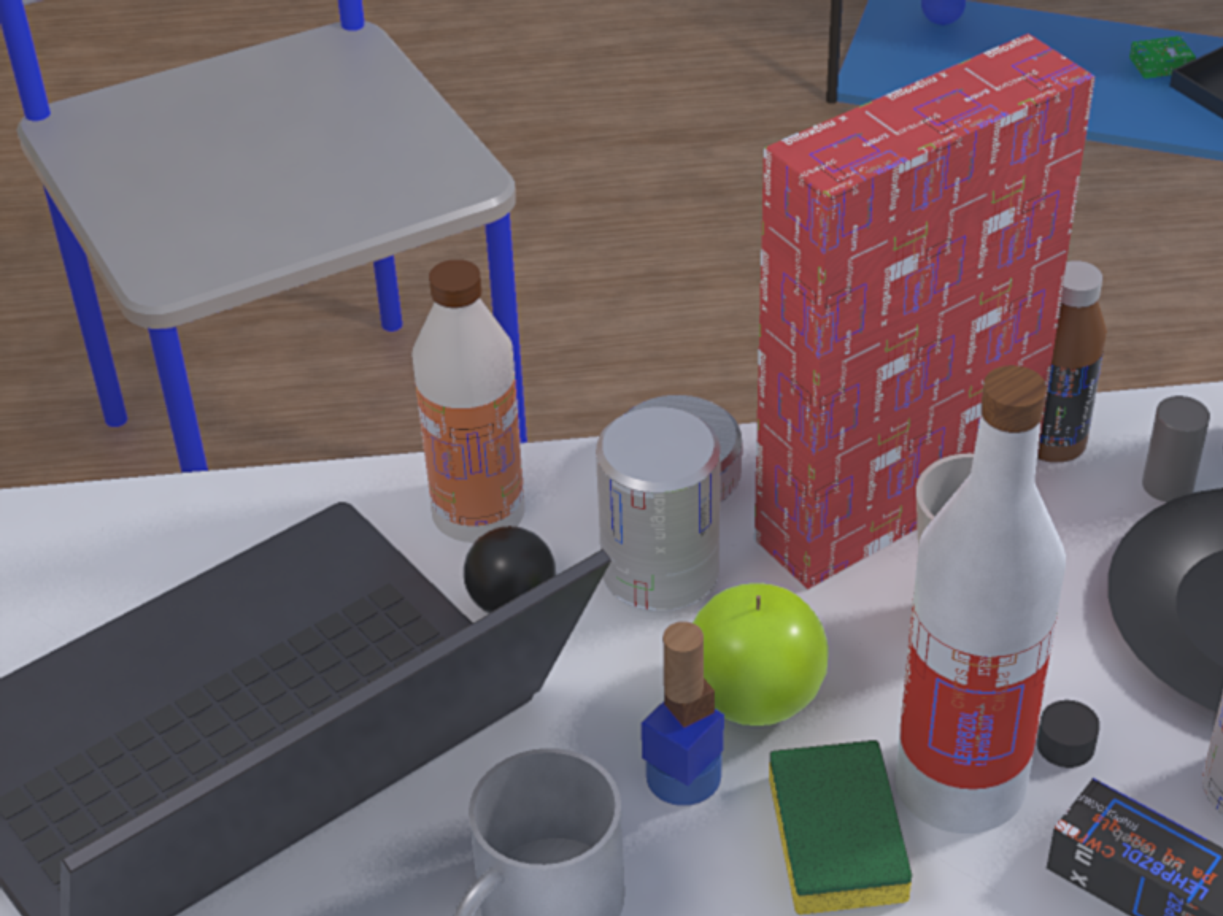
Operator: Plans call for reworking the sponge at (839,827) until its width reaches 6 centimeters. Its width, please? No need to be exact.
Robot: 7 centimeters.
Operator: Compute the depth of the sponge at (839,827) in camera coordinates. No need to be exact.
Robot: 117 centimeters.
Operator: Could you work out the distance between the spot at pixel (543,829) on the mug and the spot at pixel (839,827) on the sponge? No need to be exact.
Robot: 16 centimeters.
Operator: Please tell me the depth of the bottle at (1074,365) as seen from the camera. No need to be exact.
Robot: 136 centimeters.
